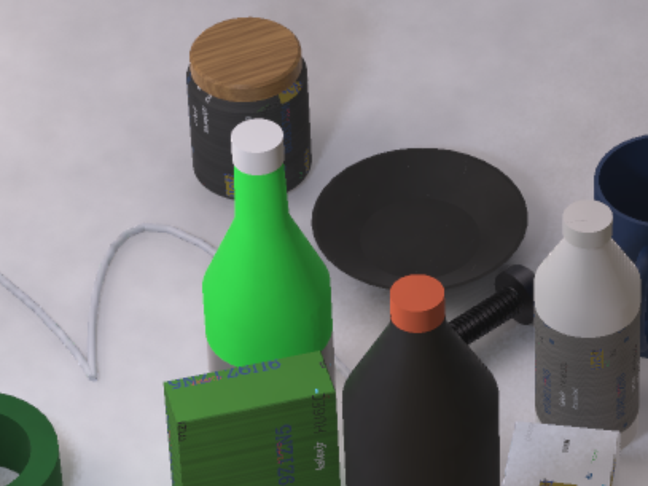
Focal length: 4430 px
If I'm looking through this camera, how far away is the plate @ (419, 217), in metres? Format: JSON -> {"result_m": 2.93}
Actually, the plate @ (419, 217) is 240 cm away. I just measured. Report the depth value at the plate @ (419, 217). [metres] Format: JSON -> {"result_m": 2.4}
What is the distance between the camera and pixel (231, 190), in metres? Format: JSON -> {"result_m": 2.41}
